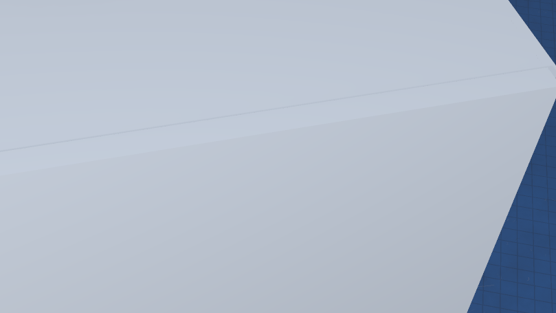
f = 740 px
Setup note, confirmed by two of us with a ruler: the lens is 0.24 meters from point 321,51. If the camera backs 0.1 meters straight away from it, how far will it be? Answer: It works out to 0.34 meters.
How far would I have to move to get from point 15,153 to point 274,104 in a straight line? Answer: Straight line: 0.075 meters.
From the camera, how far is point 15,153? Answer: 0.207 meters.
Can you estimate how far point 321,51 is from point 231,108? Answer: It comes to 0.038 meters.
